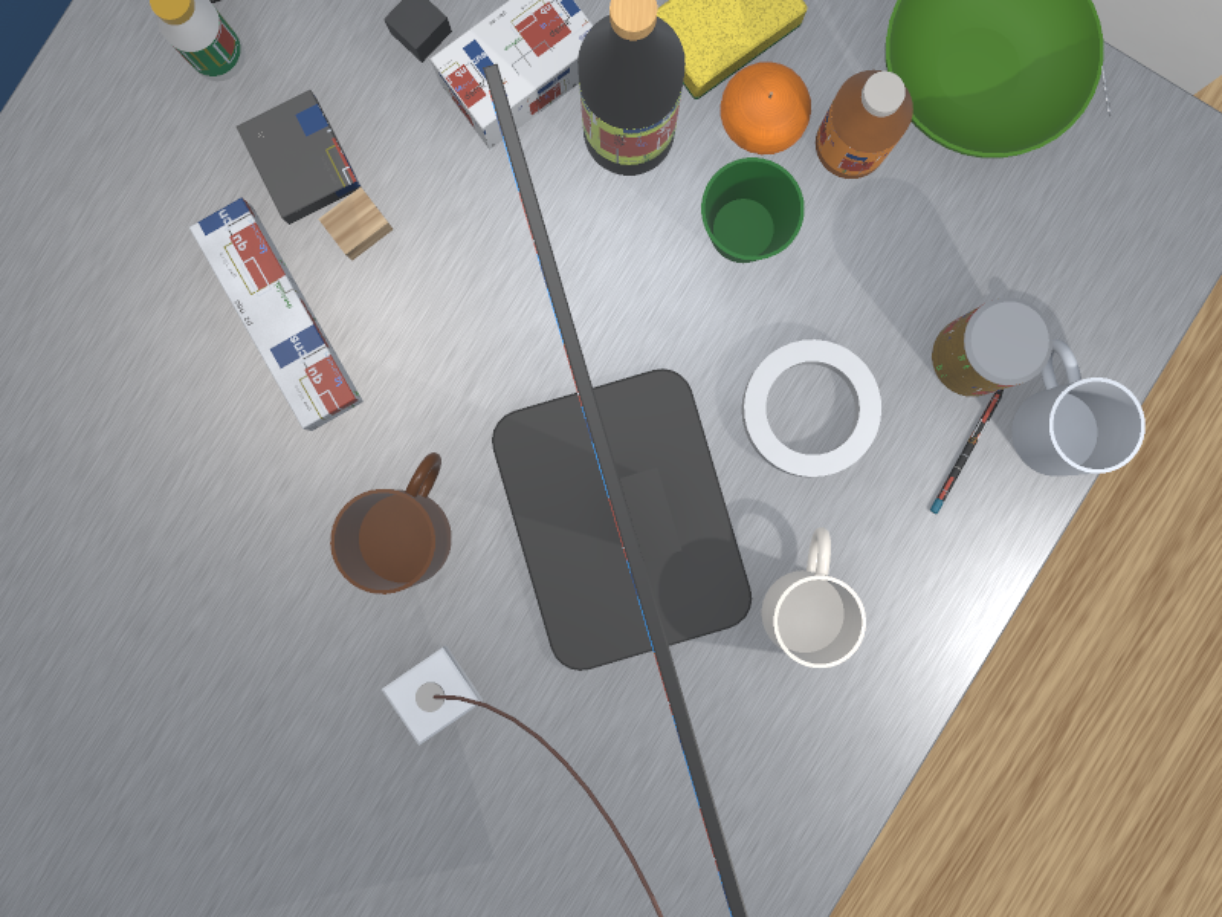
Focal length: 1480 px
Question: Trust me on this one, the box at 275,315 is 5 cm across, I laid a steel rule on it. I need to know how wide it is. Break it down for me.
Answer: Real size ~ 5.0 cm (as stated)
So the width is 5.0 cm.
